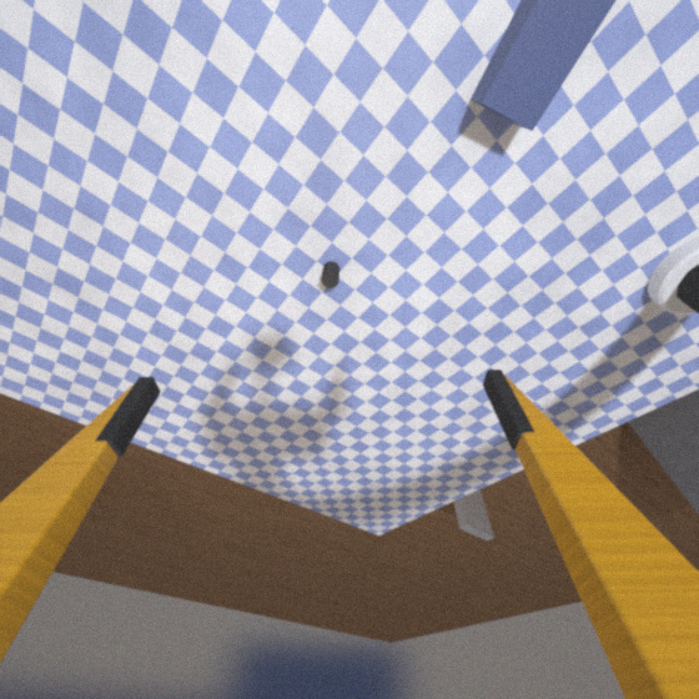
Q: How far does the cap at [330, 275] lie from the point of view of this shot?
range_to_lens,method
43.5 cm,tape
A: 43.5 cm
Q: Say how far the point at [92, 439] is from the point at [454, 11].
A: 42.4 cm
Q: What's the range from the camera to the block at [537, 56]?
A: 28.9 cm
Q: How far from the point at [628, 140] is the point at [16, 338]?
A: 89.2 cm
